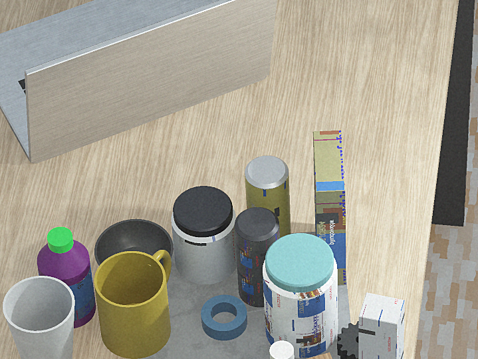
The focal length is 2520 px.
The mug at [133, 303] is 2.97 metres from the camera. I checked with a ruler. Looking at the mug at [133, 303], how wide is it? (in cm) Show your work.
Depth = 297.0 cm (as stated)
Opposite edges: (97, 304), (168, 304)
Apparent span = 168 − 97 = 71 px
Actual span = depth × apparent span / focal length = 297.0 × 71 / 2520 = 8.4 cm
